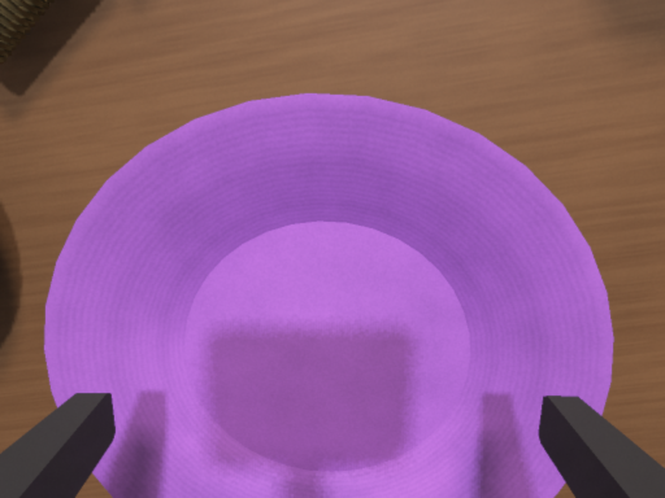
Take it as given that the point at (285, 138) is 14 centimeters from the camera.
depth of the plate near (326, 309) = 17.3 centimeters
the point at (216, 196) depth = 15.1 centimeters
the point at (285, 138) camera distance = 14 centimeters
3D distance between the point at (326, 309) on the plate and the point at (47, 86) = 11.7 centimeters
